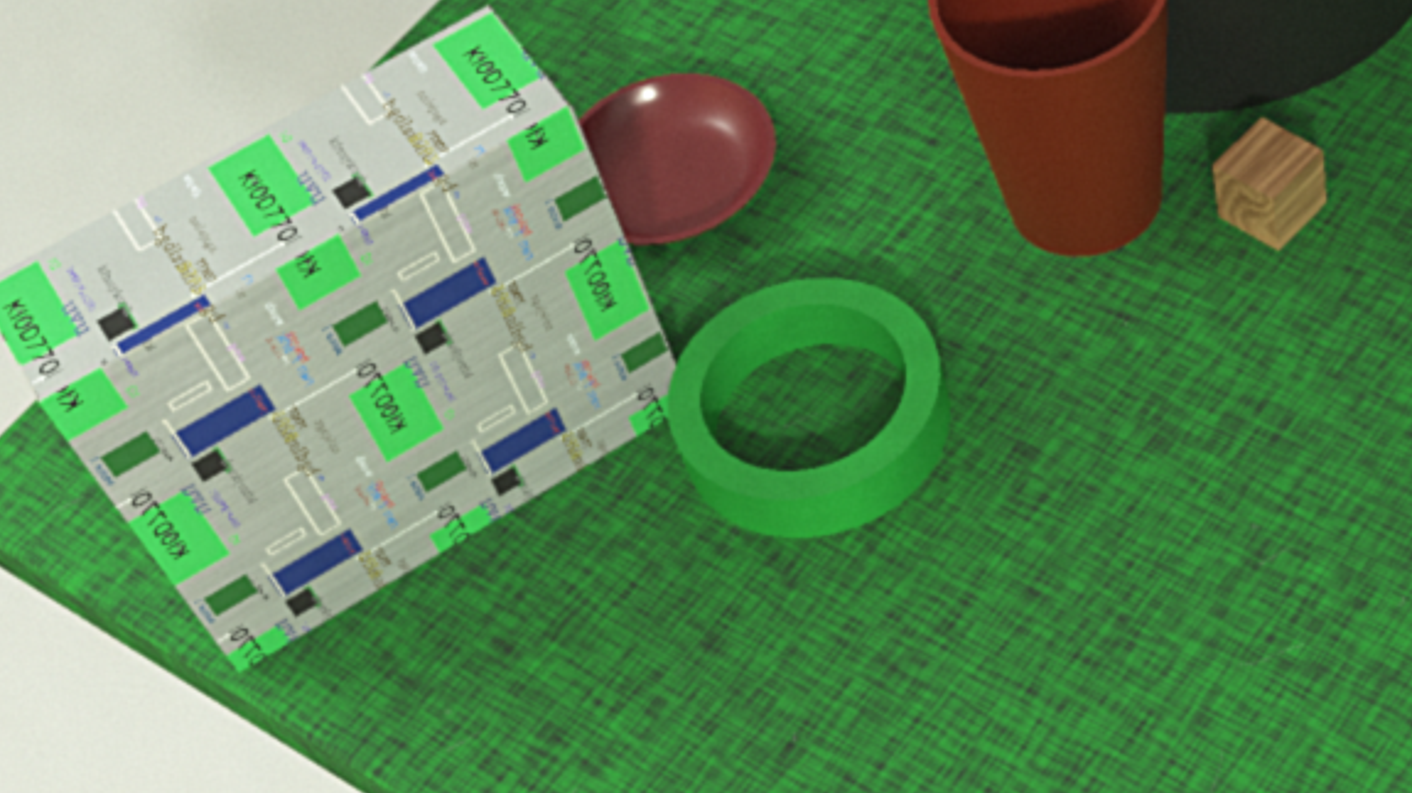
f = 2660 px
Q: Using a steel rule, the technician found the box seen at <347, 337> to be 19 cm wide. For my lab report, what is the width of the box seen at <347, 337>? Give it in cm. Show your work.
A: Physical size ≈ 19.0 cm, as given
Answer: 19.0 cm
